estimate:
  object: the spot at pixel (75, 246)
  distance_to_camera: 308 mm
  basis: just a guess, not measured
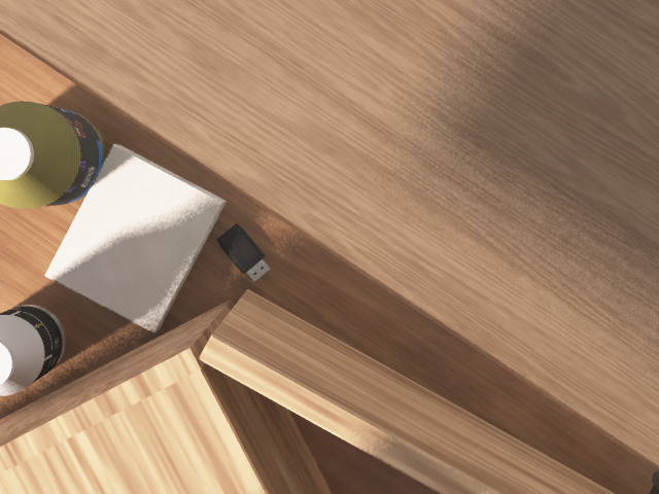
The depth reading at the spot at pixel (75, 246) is 1231 mm.
